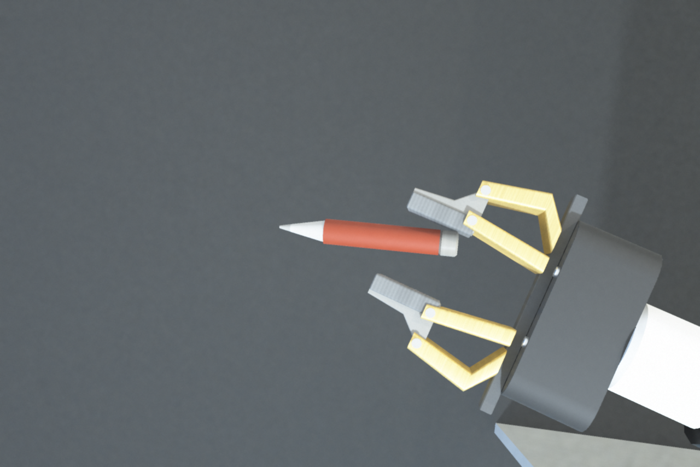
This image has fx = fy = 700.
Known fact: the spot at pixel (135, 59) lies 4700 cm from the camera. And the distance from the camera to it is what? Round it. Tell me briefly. Roughly 145 cm. The 4700 cm figure must have the wrong number or unit.
